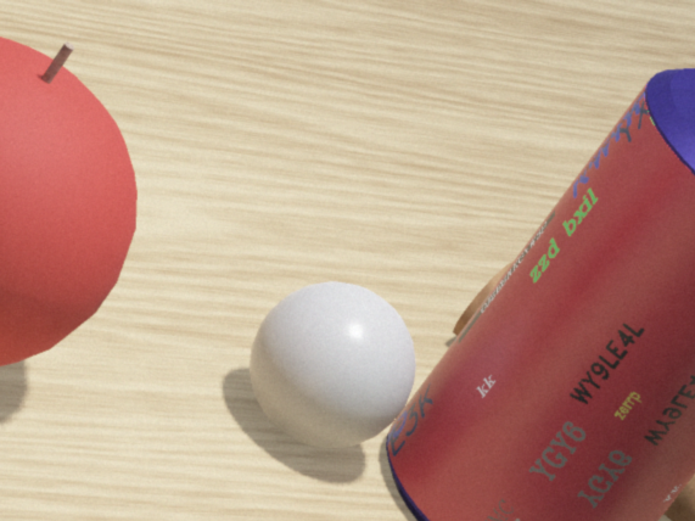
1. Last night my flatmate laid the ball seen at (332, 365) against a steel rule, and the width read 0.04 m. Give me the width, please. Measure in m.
0.04
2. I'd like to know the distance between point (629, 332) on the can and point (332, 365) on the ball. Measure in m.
0.072
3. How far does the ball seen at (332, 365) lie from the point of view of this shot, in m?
1.134
